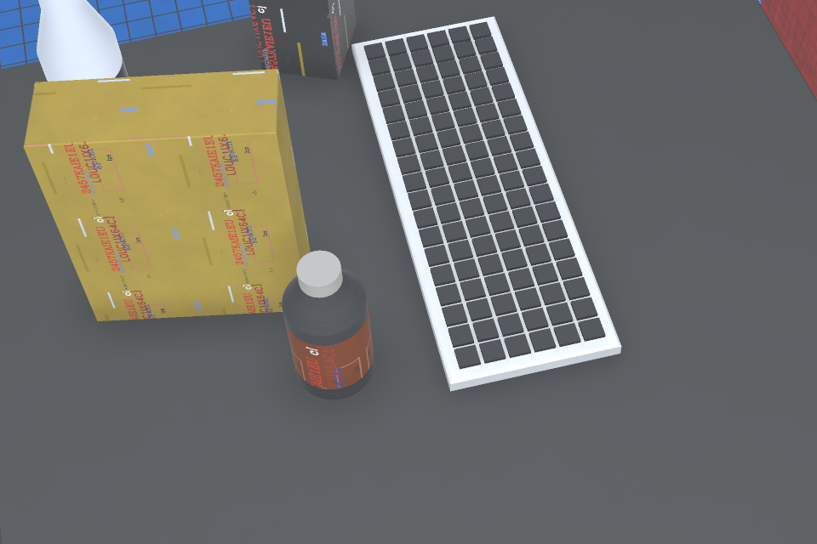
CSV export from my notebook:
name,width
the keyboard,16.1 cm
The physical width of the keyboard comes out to 16.1 cm.
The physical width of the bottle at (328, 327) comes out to 7 cm.
